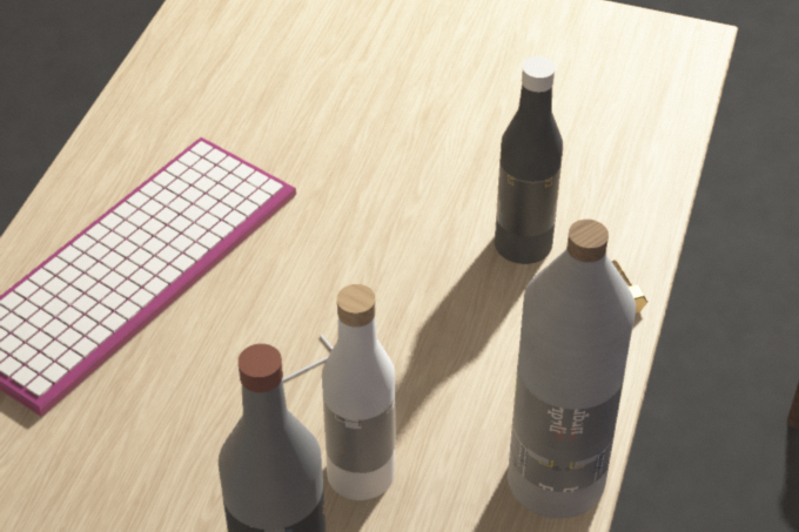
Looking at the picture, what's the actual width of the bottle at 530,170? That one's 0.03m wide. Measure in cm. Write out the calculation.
Real size ~ 3.0 cm (from the question)
No estimate is needed, so the answer is 3.0 cm.
